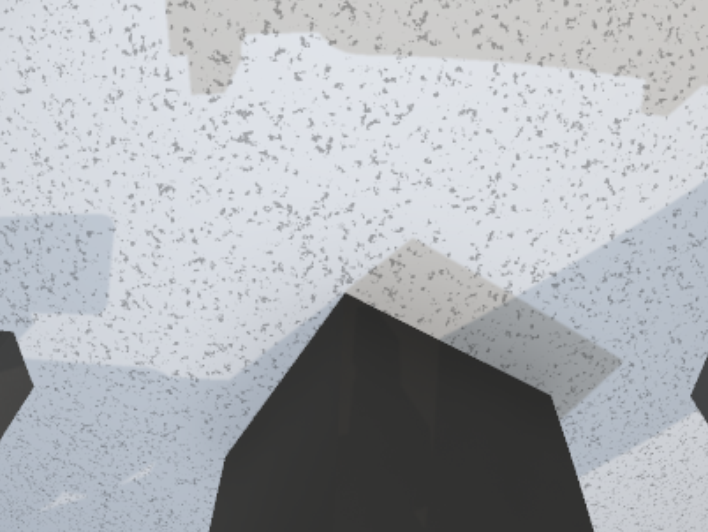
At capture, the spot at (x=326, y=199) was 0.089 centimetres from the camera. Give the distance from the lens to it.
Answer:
It looks closer to 16.2 centimetres, so I'd double-check that 0.089 centimetres.
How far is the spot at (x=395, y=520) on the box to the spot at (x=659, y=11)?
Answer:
~14.8 centimetres
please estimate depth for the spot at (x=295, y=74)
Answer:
~14.2 centimetres
